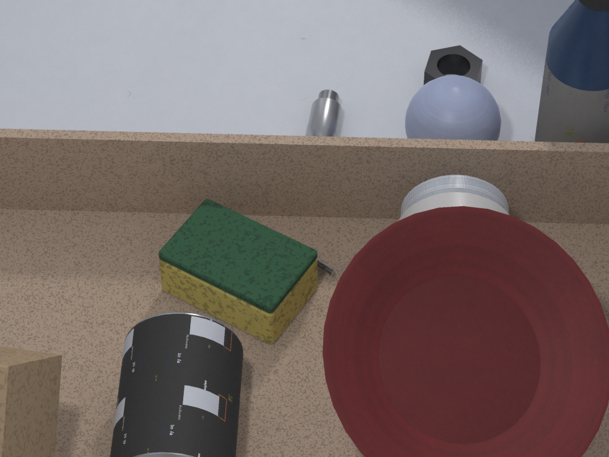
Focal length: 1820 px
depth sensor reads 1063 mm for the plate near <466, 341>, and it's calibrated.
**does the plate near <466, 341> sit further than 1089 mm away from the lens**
No.

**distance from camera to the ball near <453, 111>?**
1189 mm.

